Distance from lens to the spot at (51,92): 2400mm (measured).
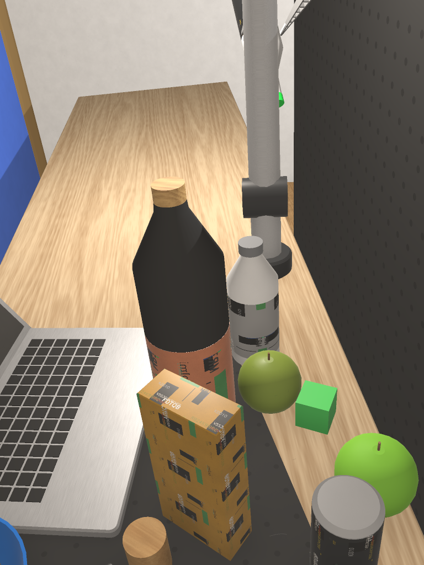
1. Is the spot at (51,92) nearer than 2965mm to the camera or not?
Yep.
